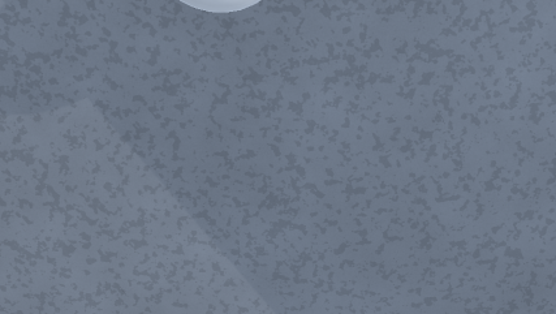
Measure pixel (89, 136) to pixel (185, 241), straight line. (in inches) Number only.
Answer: 2.6
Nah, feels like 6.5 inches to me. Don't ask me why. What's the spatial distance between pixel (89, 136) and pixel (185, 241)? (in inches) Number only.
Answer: 2.6
